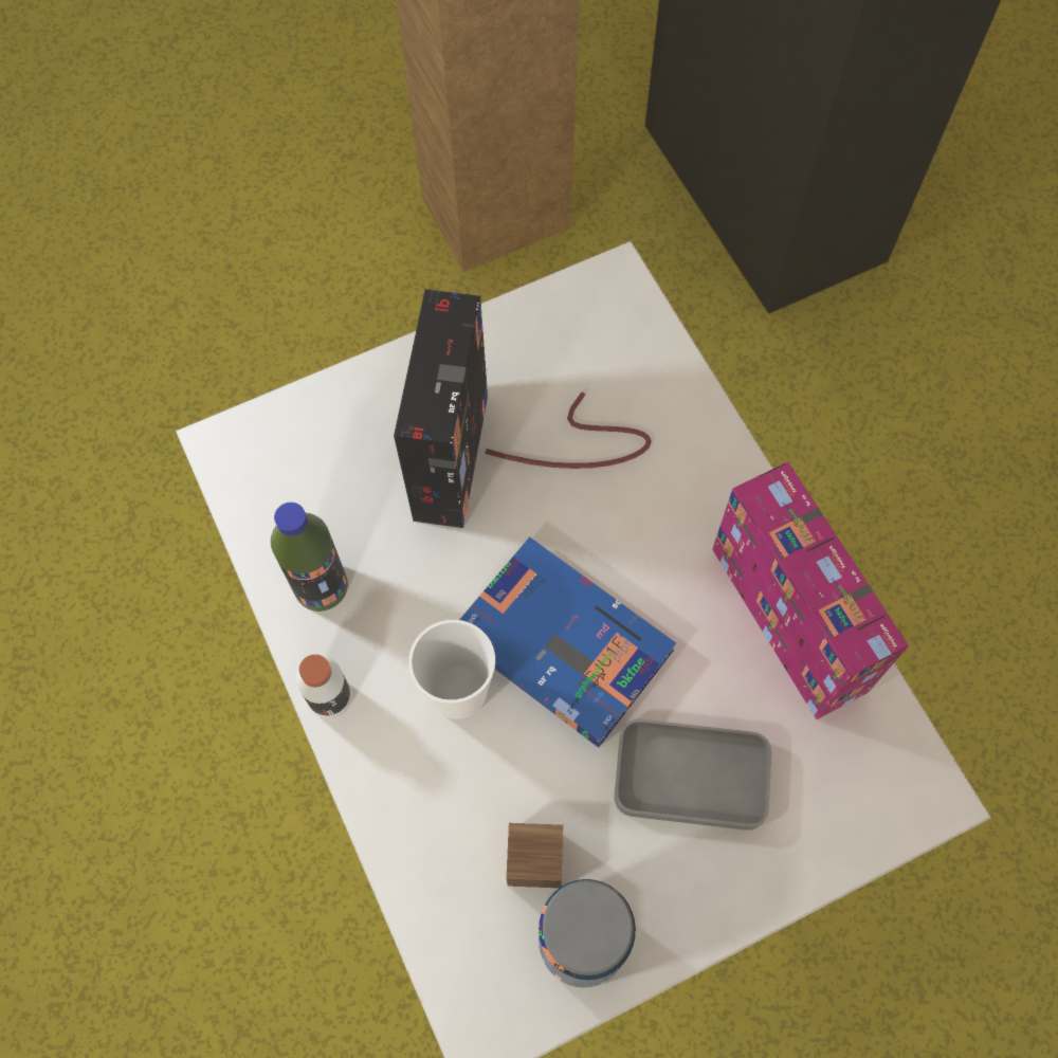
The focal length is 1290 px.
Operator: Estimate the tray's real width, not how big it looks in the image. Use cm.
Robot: Measured across, the tray comes to 10 cm.
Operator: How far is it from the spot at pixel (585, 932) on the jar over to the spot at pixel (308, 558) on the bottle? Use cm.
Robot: The segment joining the spot at pixel (585, 932) on the jar and the spot at pixel (308, 558) on the bottle has a length of 44.1 cm.
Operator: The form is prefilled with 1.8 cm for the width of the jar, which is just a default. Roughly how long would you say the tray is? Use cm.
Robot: The overall length of the tray works out to 15.6 cm.
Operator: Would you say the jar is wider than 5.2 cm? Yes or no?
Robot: Yes.
